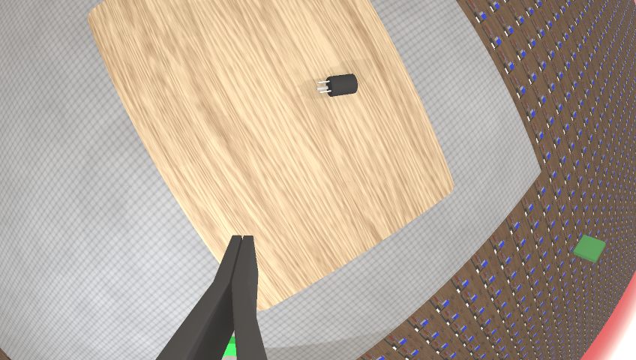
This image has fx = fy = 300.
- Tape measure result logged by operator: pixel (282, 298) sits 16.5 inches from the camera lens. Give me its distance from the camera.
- 16.5 inches.
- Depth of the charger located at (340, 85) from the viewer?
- Approx. 14 inches.
